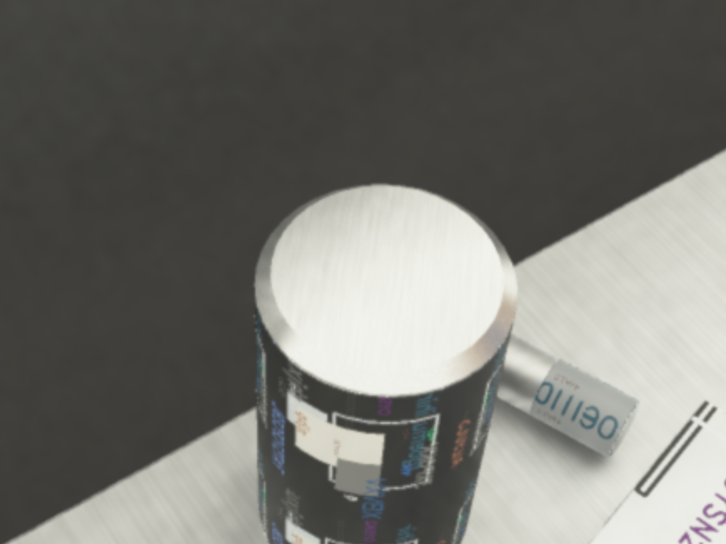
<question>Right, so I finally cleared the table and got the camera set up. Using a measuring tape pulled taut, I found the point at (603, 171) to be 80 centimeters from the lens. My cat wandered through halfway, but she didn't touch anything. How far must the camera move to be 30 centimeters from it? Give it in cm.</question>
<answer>50 centimeters</answer>
